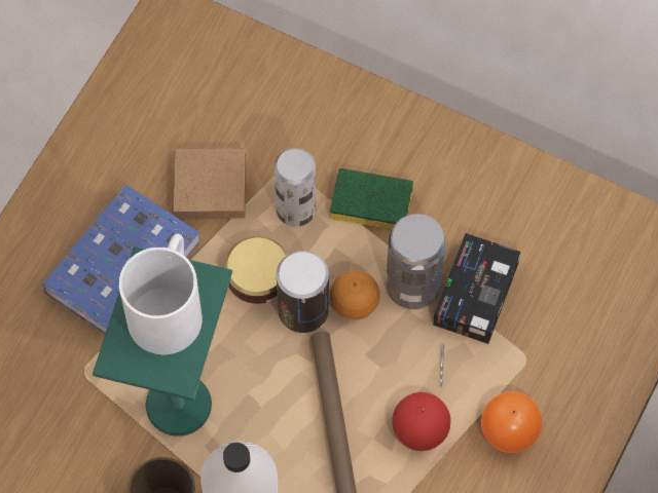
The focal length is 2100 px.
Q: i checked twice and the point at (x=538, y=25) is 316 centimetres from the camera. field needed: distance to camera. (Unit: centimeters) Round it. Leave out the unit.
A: 316
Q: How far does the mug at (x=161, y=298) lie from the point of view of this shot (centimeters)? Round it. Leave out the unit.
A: 275
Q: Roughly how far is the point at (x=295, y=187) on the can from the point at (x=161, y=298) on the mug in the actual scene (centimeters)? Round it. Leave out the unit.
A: 36
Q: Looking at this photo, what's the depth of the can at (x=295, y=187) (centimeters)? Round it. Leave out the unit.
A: 302
